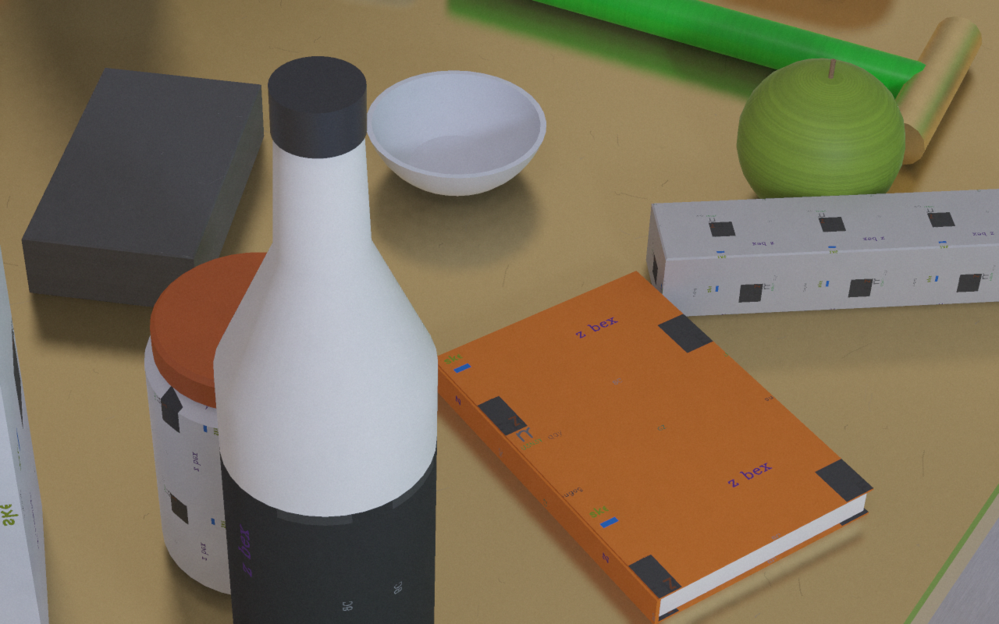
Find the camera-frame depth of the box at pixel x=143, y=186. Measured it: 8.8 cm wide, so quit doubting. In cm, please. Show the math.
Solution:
Physical size ≈ 8.8 cm (your figure)
Edge pixels: (62, 157), (231, 220)
Apparent size = √((231 - 62)² + (220 - 157)²) = 180 px
Focal length ≈ 2150 px
Depth = focal length × physical size / apparent size = 2150 × 8.8 / 180 = 105.1 cm
